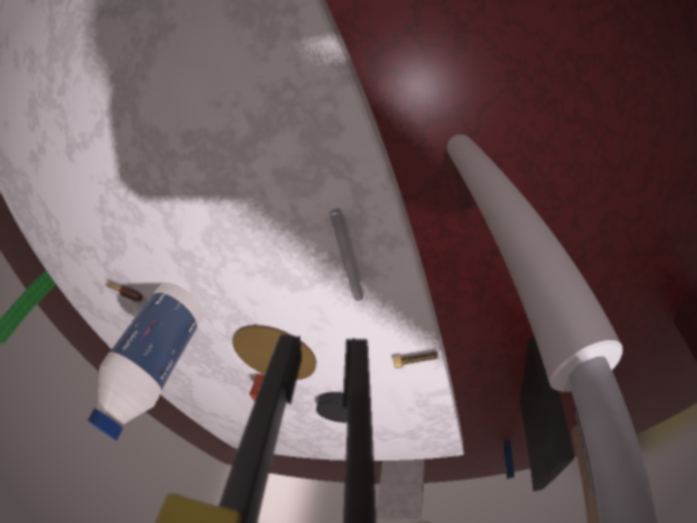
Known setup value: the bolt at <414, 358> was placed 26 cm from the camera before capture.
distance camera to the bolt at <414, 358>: 26 cm
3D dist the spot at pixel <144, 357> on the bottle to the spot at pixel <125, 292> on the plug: 12 cm
